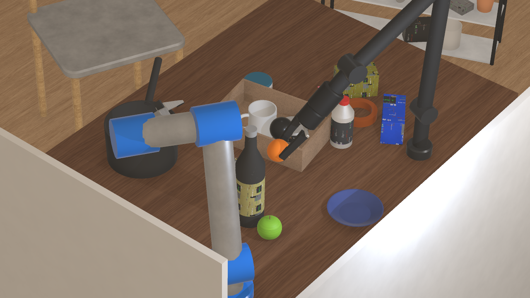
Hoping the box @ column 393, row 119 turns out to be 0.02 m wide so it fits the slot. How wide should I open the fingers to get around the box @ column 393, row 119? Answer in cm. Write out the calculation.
Distance from the camera ≈ 400.1 cm
Edge pixels: (381, 118), (404, 120)
Size in the image = sqrt((404 - 381)^2 + (120 - 118)^2) = 23 px
Focal length ≈ 1450 px
Physical size = distance from the camera * size in the image / focal length = 400.1 * 23 / 1450 = 6.3 cm
